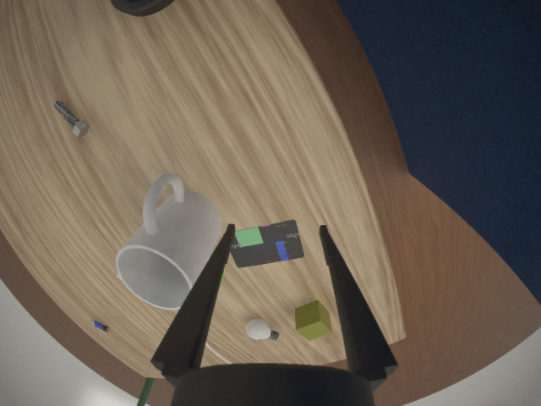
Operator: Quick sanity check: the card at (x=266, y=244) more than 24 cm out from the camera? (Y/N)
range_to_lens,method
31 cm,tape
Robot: Y
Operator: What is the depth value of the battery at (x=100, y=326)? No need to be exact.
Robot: That's 46 cm.
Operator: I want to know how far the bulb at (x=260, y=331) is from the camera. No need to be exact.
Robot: The camera is 36 cm from the bulb at (x=260, y=331).
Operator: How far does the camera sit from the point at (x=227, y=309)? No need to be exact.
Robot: The camera is 38 cm from the point at (x=227, y=309).
